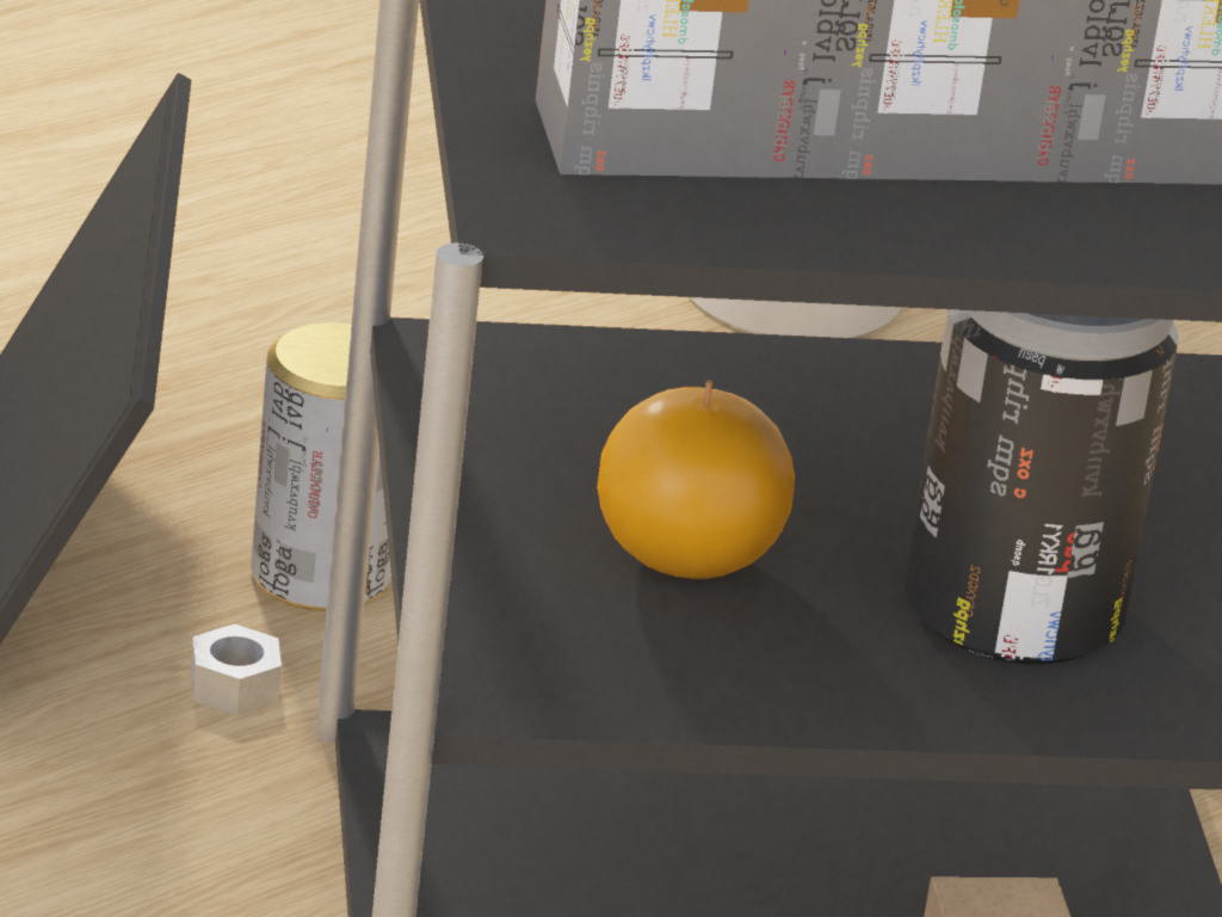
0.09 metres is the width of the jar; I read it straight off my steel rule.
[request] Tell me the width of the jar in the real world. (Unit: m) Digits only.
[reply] 0.09
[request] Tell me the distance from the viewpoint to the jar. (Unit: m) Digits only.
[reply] 1.84
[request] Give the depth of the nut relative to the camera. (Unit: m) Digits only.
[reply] 2.19
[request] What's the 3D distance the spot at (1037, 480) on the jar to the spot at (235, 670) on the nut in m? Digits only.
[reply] 0.5
